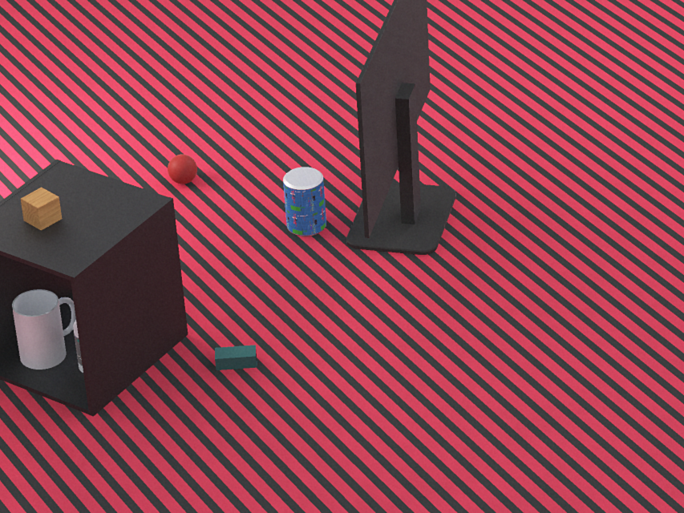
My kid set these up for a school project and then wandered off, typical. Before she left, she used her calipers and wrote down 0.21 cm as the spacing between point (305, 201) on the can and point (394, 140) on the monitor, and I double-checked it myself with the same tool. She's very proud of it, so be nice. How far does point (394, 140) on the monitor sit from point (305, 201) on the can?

That 0.21 cm doesn't fit this picture. I'd estimate 0.21 m.

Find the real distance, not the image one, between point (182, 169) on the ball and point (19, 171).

0.34 m

